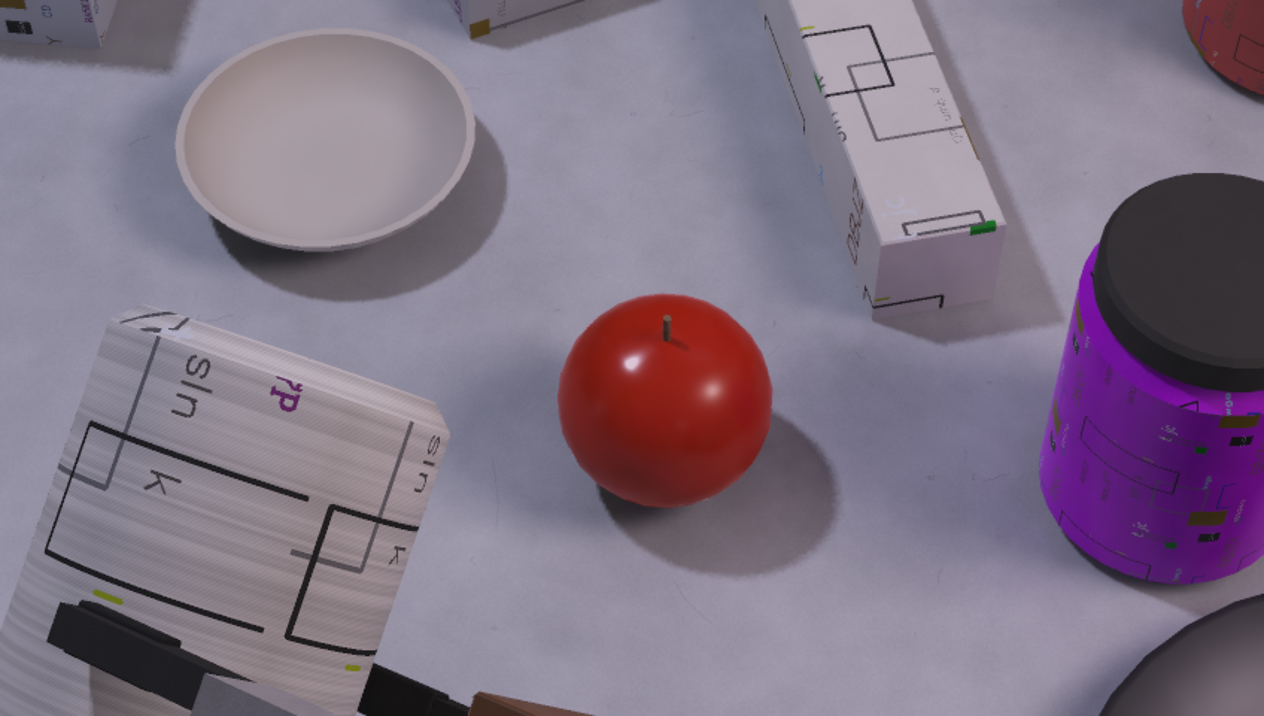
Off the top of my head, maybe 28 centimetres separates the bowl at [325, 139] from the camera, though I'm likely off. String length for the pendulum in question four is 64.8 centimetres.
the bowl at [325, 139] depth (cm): 89.6
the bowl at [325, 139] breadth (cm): 10.5
